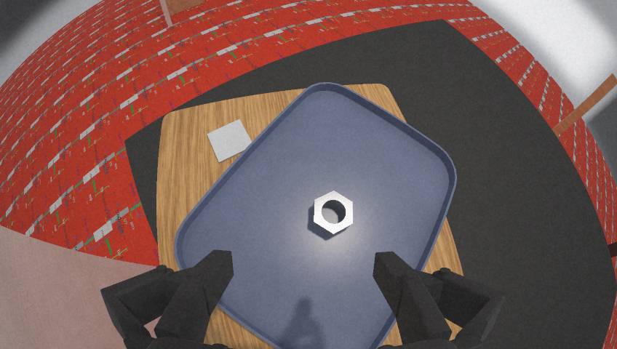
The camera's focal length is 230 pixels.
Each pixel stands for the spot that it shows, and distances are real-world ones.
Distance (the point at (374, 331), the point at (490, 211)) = 9.3 inches
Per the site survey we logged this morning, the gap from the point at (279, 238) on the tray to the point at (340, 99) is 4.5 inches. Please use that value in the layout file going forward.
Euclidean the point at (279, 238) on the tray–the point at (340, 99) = 4.5 inches
